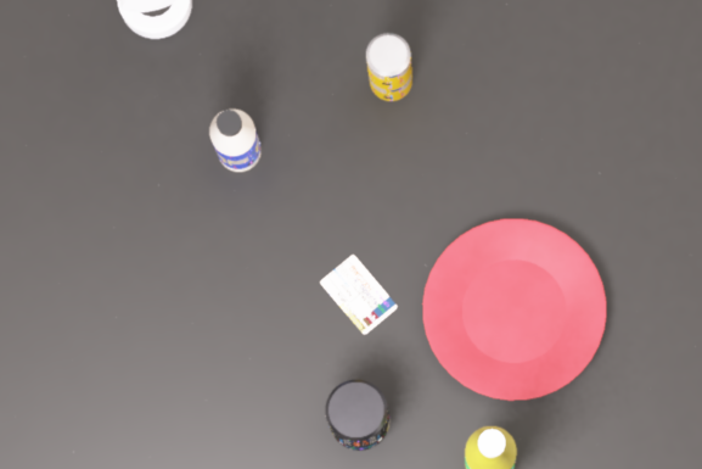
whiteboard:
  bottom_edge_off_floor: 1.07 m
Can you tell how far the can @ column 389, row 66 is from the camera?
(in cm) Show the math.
Real span ≈ 5.2 cm
Edges: (367, 68), (411, 65)
Apparent span = √((411 − 367)² + (68 − 65)²) = 44 px
Focal length ≈ 2710 px
Depth = focal length × real span ÷ apparent span = 2710 × 5.2 ÷ 44 = 320.3 cm
